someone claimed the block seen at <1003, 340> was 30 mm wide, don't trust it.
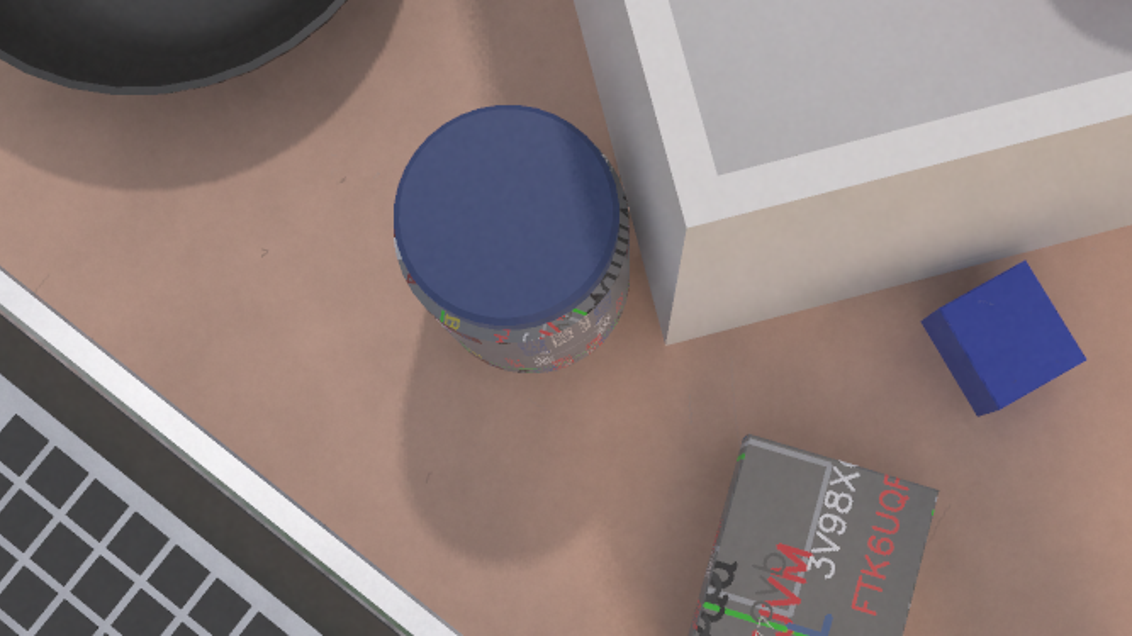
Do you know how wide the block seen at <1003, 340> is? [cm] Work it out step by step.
Distance ≈ 51.7 cm
Edge pixels: (951, 370), (1055, 308)
Size in pixels = √((1055 - 951)² + (370 - 308)²) = 121 px
Focal length ≈ 1460 px
Actual size = distance × size in pixels / focal length = 51.7 × 121 / 1460 = 4.3 cm
